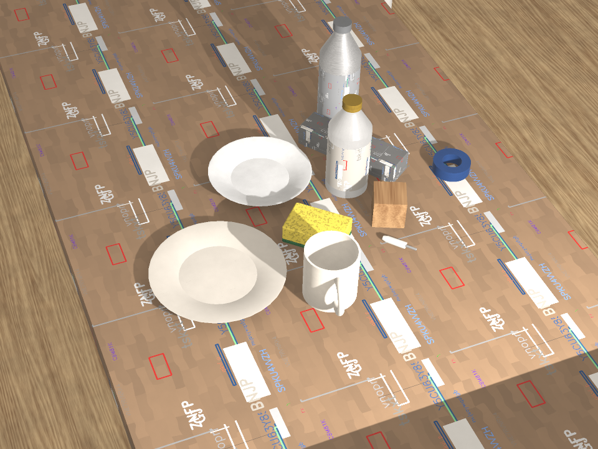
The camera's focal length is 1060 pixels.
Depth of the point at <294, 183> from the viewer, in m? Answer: 1.7m.
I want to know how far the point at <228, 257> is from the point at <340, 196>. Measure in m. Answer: 0.22m or so.
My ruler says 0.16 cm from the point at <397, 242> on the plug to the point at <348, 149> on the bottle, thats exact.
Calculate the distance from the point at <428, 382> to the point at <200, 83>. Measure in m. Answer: 0.74m
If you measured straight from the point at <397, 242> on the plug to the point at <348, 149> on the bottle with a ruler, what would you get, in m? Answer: Roughly 0.16m. The 0.16 cm figure must have the wrong number or unit.
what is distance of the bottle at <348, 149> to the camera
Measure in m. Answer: Somewhere near 1.62m.
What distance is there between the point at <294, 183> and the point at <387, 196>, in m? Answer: Estimated: 0.16m.
